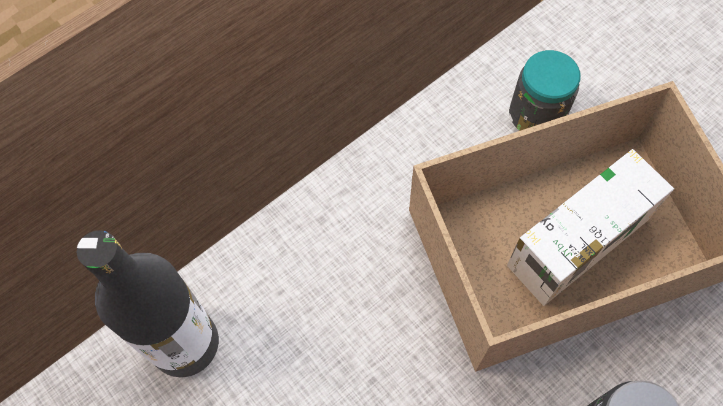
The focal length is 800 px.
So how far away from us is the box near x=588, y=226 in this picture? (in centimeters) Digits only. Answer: 82.6
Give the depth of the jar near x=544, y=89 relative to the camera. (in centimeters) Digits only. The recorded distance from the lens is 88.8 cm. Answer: 88.8
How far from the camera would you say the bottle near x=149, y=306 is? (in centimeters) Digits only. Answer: 67.8
